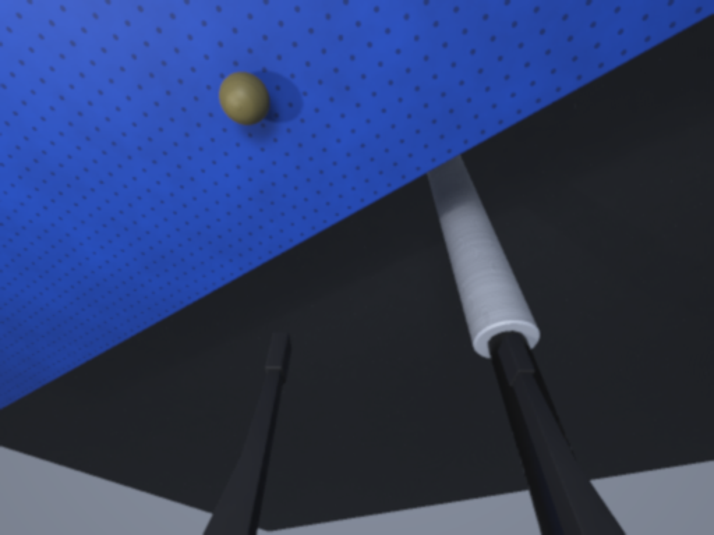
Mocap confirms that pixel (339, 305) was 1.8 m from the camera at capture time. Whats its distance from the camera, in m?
1.8 m

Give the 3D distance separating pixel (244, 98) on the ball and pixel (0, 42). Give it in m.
~0.208 m

